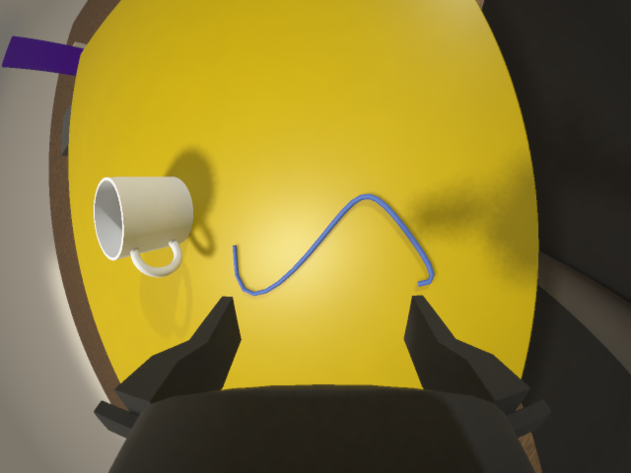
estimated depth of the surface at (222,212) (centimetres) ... 25.9
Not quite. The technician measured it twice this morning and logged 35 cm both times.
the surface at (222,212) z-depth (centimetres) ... 35
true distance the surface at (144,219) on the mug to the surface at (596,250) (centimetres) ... 103.4
